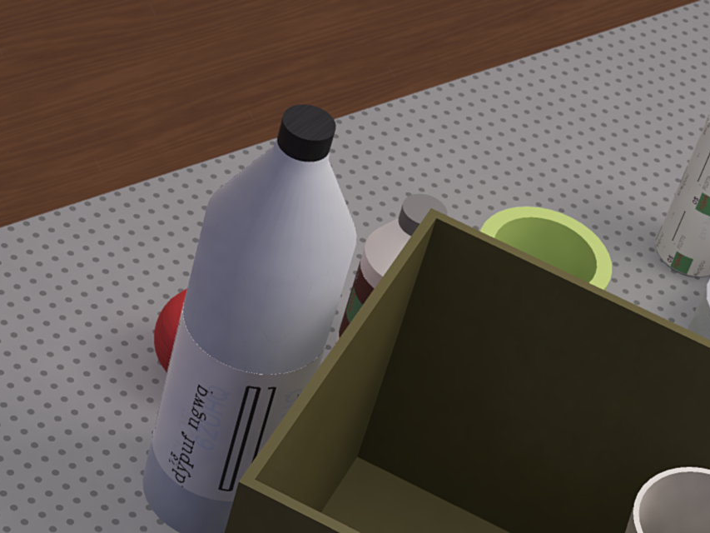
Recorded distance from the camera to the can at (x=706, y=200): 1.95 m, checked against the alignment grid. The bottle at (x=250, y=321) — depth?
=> ~1.52 m
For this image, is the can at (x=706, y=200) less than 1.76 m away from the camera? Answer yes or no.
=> no
